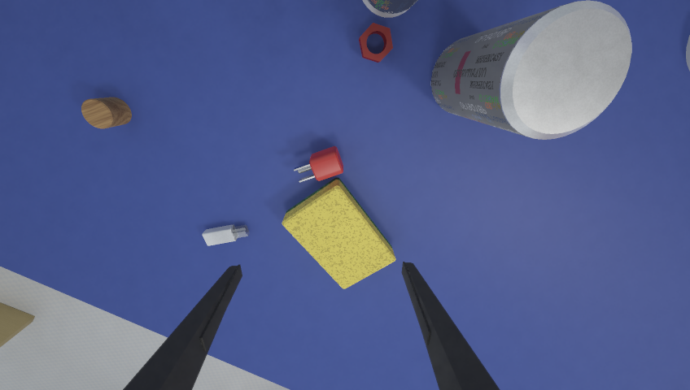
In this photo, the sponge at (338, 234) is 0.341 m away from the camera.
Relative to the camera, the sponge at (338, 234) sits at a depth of 0.341 m.
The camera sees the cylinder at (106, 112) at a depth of 0.276 m.
